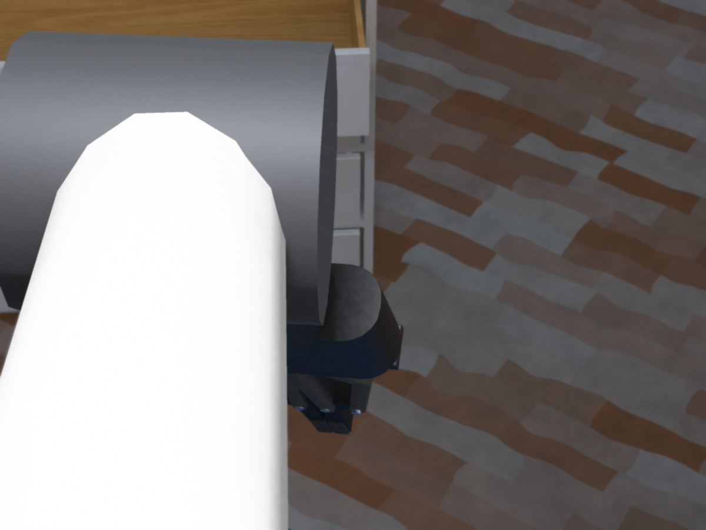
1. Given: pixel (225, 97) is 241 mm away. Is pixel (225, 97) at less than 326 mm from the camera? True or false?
true
